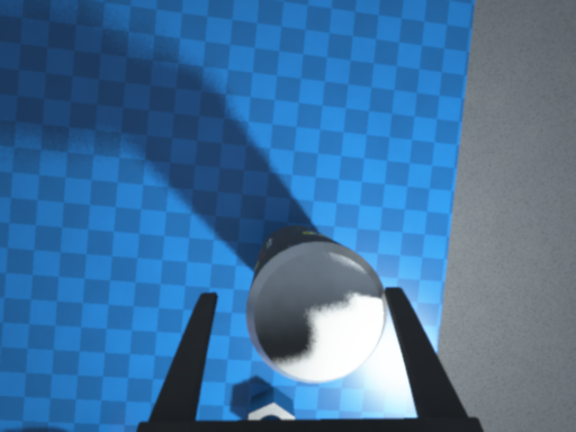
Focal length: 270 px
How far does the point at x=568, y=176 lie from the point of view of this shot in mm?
That's 1091 millimeters.
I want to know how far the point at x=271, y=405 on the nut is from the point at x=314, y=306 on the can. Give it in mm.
About 159 millimeters, straight-line.
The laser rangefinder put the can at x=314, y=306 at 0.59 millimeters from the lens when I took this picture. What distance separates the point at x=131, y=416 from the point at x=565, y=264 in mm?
Approximately 1535 millimeters.
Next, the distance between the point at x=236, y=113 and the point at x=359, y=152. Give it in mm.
About 114 millimeters.
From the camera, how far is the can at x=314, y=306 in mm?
About 120 millimeters, going by the photo. Is 0.59 millimeters a typo?
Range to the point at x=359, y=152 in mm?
Roughly 243 millimeters from the viewpoint.
